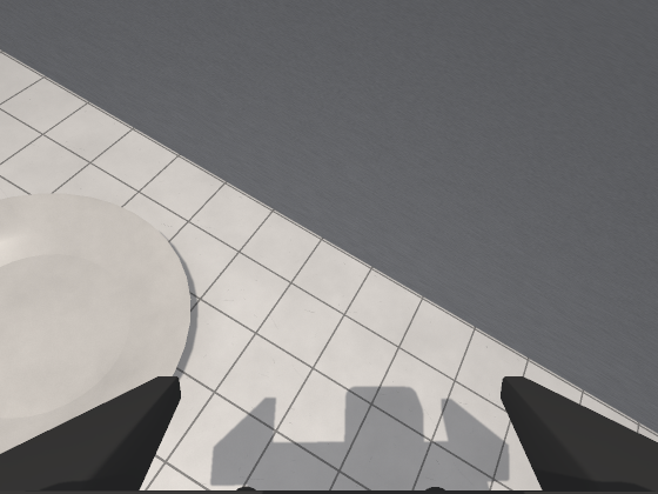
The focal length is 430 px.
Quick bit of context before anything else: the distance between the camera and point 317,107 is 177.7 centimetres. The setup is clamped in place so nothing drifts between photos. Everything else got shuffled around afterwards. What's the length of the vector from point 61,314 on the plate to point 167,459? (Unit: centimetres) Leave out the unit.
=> 16.4
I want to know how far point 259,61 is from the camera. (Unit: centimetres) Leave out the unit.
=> 185
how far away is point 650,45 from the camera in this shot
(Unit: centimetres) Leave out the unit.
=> 255.7
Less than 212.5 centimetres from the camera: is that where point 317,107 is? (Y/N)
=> Y.
